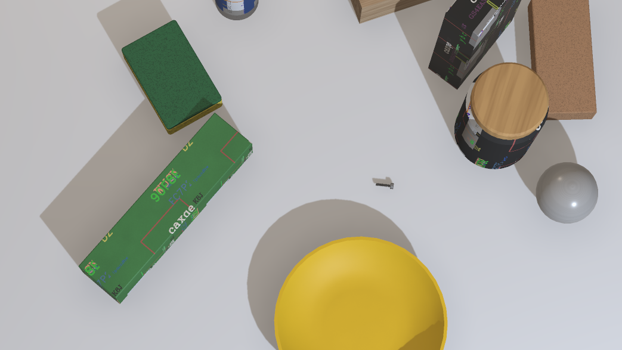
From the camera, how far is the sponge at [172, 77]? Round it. 1.5 m.
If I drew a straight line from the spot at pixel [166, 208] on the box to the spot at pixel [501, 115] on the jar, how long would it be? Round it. 0.3 m.
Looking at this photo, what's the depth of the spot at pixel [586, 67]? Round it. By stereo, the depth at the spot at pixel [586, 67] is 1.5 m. 1.5 m.
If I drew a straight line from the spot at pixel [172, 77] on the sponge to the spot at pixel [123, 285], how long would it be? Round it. 0.2 m.
